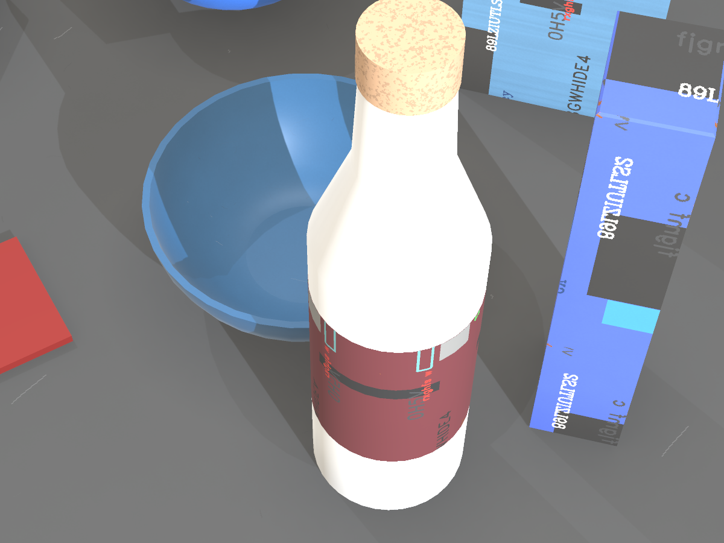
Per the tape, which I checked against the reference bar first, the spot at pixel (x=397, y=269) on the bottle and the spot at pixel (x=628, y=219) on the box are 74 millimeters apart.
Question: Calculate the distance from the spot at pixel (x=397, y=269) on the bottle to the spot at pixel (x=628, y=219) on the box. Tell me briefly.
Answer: 74 millimeters, as you mentioned.

